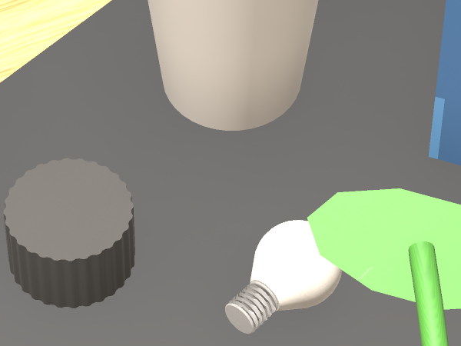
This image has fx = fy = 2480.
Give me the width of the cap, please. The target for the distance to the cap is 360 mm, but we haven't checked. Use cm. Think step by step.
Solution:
Depth ≈ 76.2 cm
Edge pixels: (6, 235), (134, 230)
Apparent size = √((134 − 6)² + (235 − 230)²) = 128 px
Real size = depth × apparent size / focal length = 76.2 × 128 / 2480 = 3.9 cm
